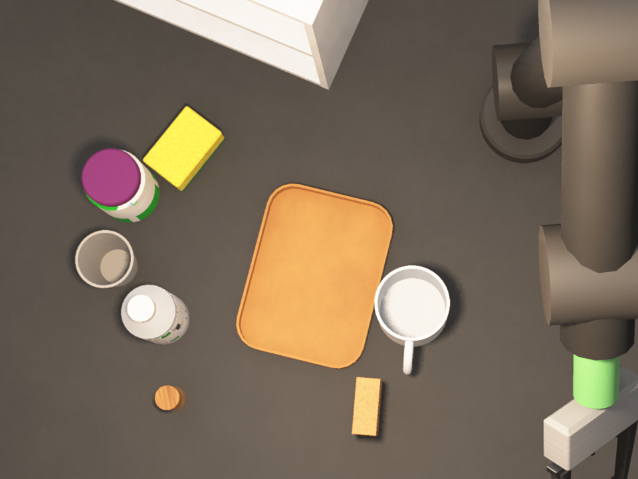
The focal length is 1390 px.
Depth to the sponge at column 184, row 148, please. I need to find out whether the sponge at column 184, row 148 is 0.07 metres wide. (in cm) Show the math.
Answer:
Actual size ≈ 8.6 cm
Edges: (162, 176), (206, 121)
Size in the image = sqrt((206 - 162)^2 + (176 - 121)^2) = 70 px
Distance from the camera = focal length * actual size / size in the image = 1390 * 8.6 / 70 = 170.8 cm
